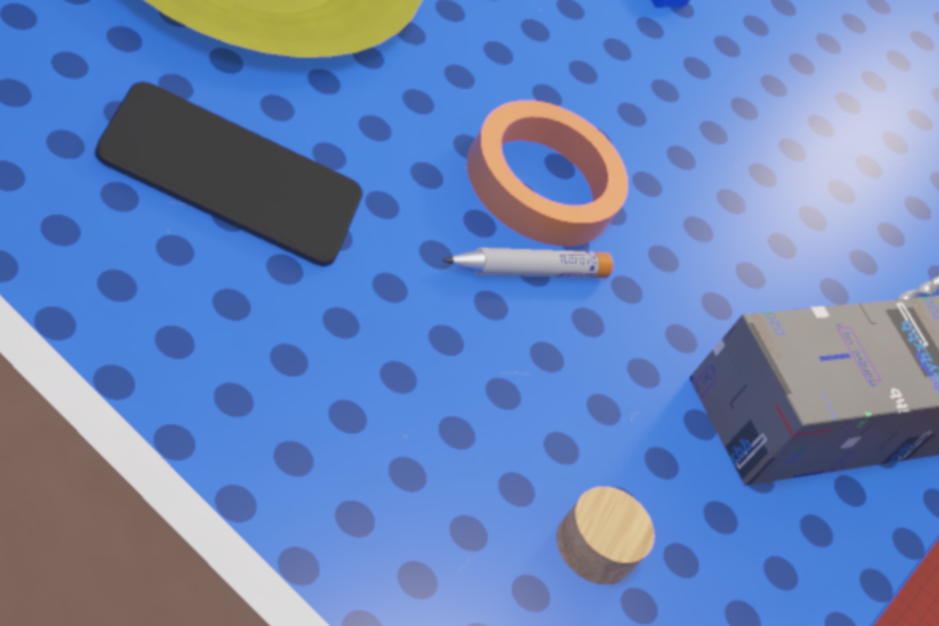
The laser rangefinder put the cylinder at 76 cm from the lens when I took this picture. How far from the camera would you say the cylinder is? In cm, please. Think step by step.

Distance = 76.0 cm (as stated)
There's nothing to calculate: the depth is 76.0 cm.
